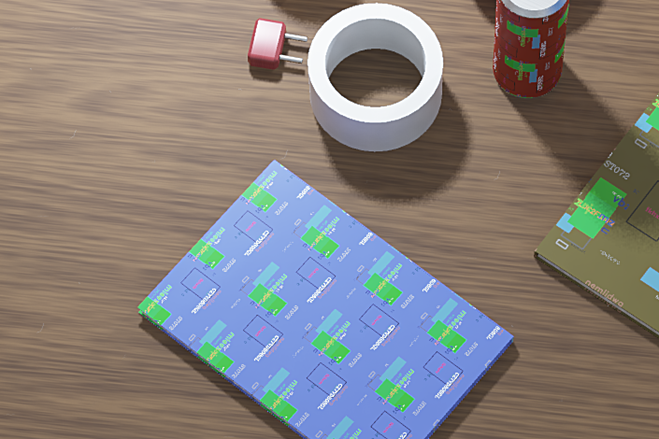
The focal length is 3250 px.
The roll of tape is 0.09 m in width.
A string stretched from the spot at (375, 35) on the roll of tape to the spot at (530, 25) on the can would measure 0.14 m.
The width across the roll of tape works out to 0.09 m.
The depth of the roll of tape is 2.24 m.
